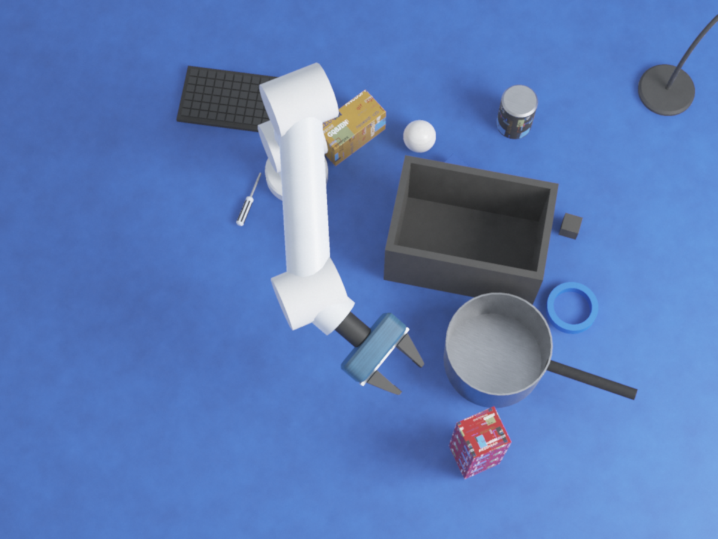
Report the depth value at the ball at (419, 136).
2.48 metres
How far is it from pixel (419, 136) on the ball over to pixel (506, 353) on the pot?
0.48 metres
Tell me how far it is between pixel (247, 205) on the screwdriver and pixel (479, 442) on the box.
0.71 metres
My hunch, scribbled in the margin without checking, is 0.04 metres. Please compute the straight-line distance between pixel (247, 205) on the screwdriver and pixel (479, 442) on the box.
0.71 metres
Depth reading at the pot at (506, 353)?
2.39 metres
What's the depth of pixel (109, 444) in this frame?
2.33 metres
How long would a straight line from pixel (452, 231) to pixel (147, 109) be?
0.7 metres
